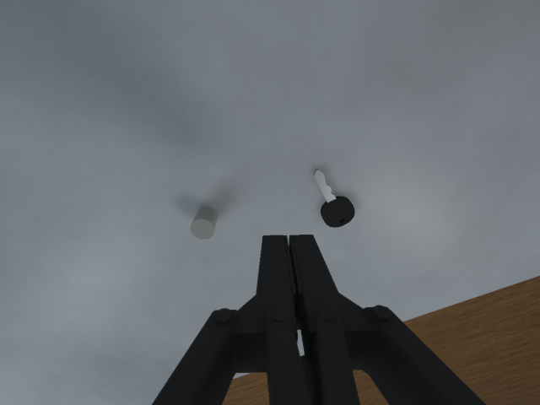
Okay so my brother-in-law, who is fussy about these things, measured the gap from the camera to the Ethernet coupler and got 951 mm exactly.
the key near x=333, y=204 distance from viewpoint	173 mm.
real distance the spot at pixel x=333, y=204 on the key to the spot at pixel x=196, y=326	170 mm.
